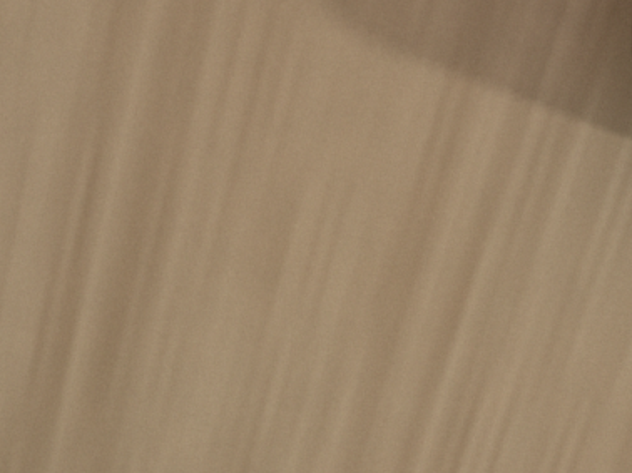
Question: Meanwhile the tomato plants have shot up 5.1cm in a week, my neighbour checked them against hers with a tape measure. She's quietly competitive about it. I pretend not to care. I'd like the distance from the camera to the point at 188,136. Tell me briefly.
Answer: 14cm from the camera.

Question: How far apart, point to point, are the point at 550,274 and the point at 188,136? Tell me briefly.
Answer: They're about 7.3cm apart.

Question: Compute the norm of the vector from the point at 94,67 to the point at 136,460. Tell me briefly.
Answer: It comes to 7.7cm.

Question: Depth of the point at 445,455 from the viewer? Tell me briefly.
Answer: Roughly 15.1cm.

